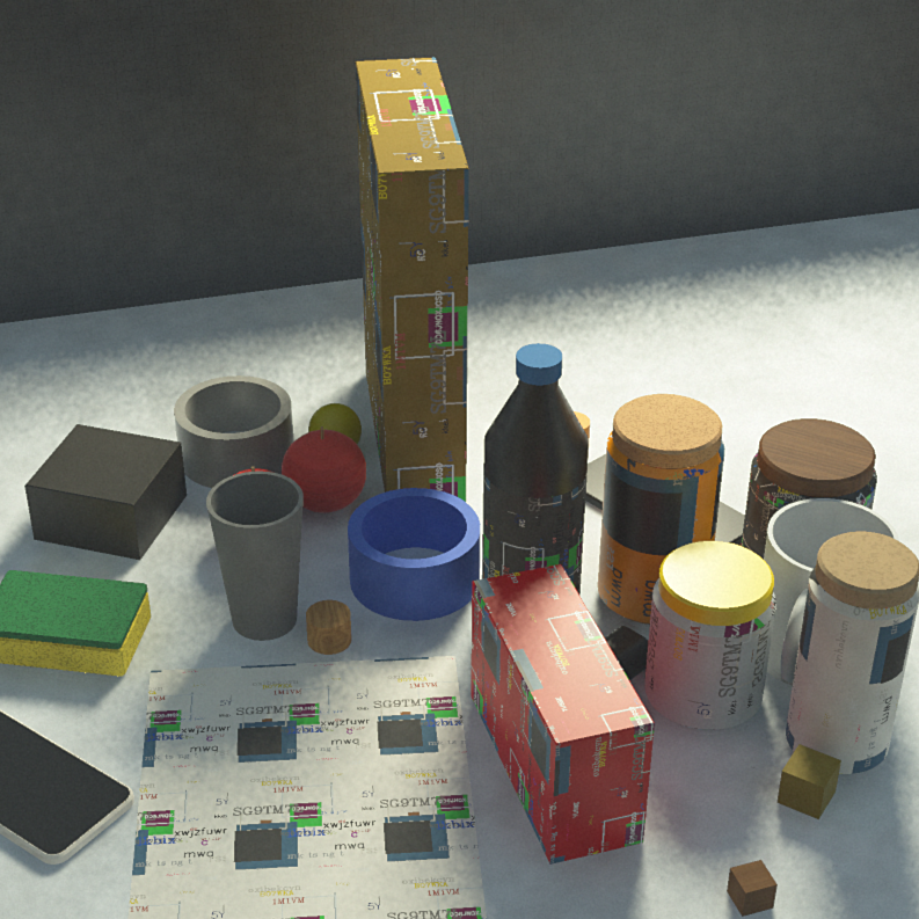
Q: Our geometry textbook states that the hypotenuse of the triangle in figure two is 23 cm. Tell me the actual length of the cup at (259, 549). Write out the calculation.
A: Distance: about 121.6 cm
Endpoints: (254, 472), (254, 639)
Apparent size = 639 - 472 = 167 px
Focal length: about 1750 px
True size = distance * apparent size / focal length = 121.6 * 167 / 1750 = 11.6 cm
